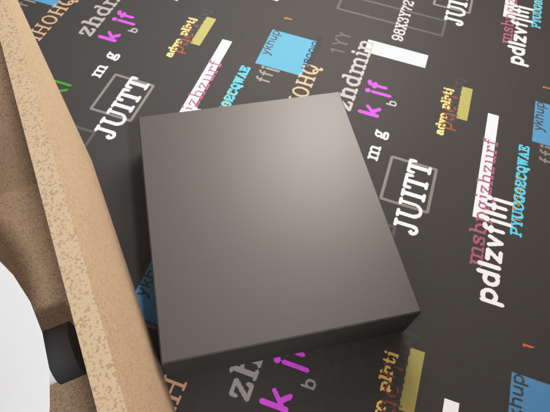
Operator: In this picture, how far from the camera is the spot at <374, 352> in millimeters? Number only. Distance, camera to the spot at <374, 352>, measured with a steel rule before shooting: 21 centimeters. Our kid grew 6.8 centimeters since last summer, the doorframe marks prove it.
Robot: 210
